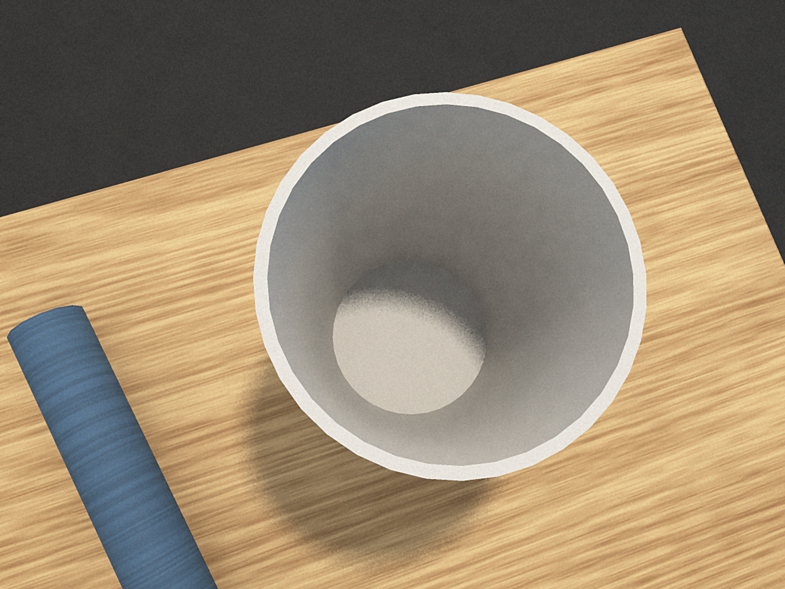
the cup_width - 88 millimetres
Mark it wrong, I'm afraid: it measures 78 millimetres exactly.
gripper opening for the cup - 78 millimetres
